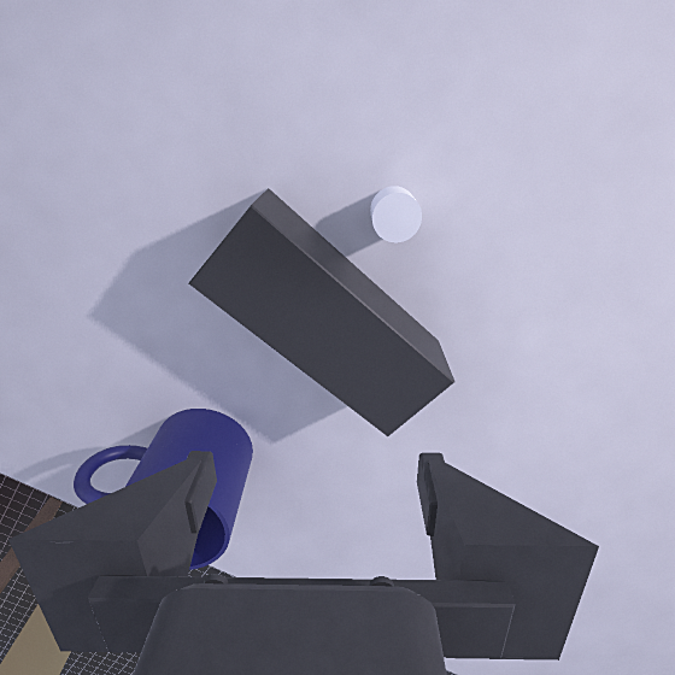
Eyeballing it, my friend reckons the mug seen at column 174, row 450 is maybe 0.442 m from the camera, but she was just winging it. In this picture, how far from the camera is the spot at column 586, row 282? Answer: Approximately 0.288 m.
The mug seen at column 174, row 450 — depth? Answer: Approximately 0.296 m.
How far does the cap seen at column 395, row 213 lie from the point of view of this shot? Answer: Approximately 0.248 m.
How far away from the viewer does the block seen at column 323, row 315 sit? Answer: Approximately 0.242 m.
